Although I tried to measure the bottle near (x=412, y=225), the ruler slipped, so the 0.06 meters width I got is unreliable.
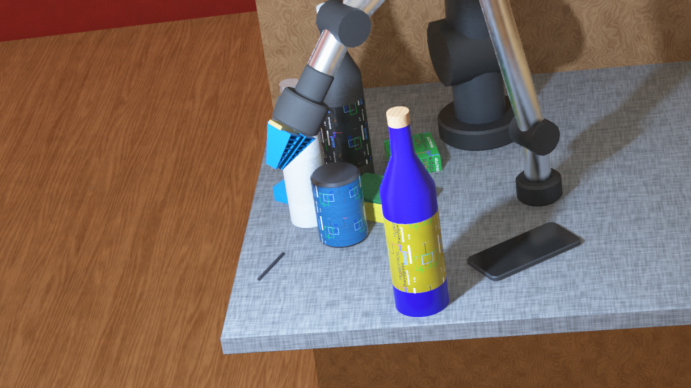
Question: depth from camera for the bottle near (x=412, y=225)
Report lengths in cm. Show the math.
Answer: True size ≈ 7.5 cm
Edges: (383, 215), (438, 208)
Size in the image = √((438 - 383)² + (215 - 208)²) = 55 px
Focal length ≈ 1930 px
Depth = focal length × true size / size in the image = 1930 × 7.5 / 55 = 263.2 cm
